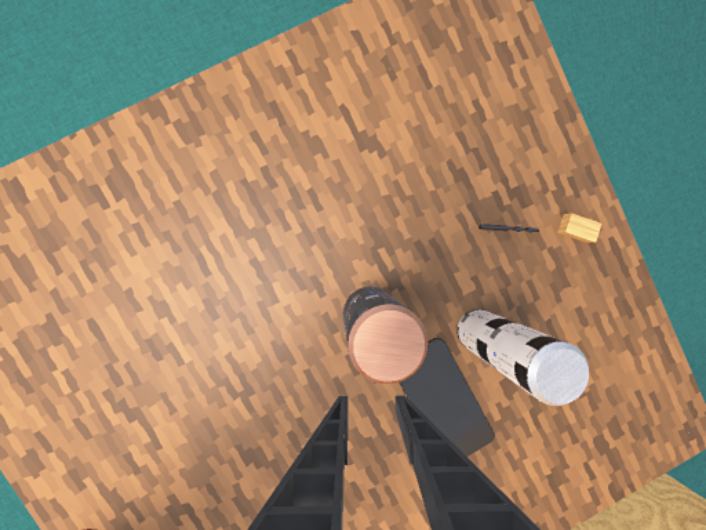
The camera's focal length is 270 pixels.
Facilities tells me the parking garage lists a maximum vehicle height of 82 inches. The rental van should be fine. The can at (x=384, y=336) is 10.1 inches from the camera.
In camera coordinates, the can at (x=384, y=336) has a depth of 10.1 inches.
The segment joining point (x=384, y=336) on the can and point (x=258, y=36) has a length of 54.1 inches.
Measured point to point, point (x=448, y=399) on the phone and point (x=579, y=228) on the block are 12.5 inches apart.
